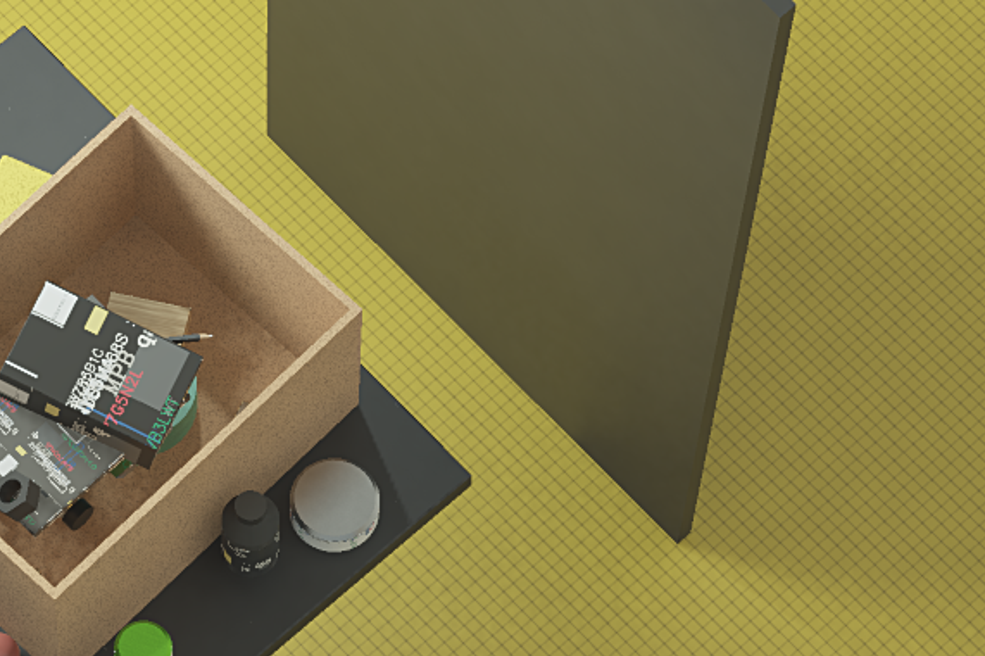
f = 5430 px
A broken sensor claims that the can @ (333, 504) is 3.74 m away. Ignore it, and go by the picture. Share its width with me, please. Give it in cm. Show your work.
Distance from the camera: about 512.4 cm
Opposite edges: (290, 504), (378, 504)
Apparent size = 378 - 290 = 88 px
True size = distance from the camera * apparent size / focal length = 512.4 * 88 / 5430 = 8.3 cm
